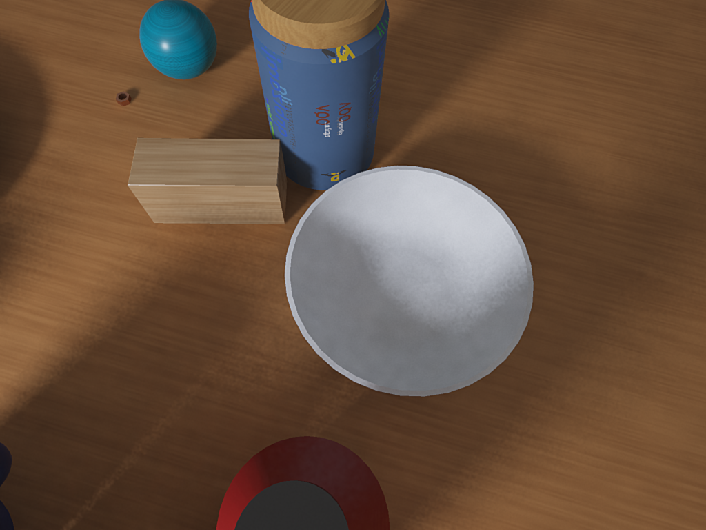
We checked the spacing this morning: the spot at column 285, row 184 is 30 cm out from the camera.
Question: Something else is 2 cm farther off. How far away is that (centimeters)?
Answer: It works out to 32 cm.

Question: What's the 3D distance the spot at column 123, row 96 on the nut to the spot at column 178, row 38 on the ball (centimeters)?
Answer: The direct distance between the spot at column 123, row 96 on the nut and the spot at column 178, row 38 on the ball works out to 6 cm.

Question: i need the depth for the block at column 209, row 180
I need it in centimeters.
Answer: Seen from the camera, the block at column 209, row 180 lies at a depth of 26 cm.

